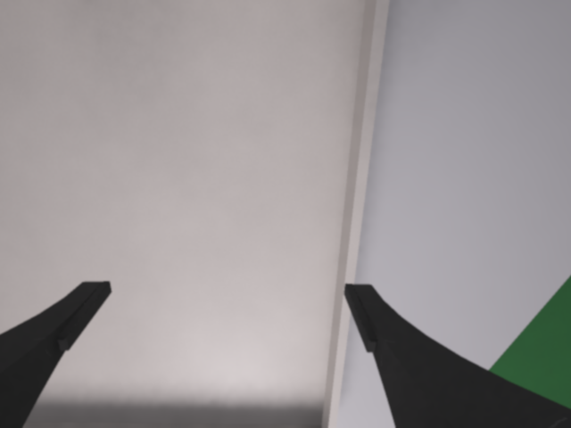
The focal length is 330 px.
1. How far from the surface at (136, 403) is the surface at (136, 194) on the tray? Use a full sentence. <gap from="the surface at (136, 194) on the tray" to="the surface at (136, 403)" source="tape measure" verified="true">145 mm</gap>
Going straight from the surface at (136, 194) on the tray to the surface at (136, 403) covers 145 mm.
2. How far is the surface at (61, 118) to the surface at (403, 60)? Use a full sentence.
The direct distance between the surface at (61, 118) and the surface at (403, 60) works out to 160 mm.
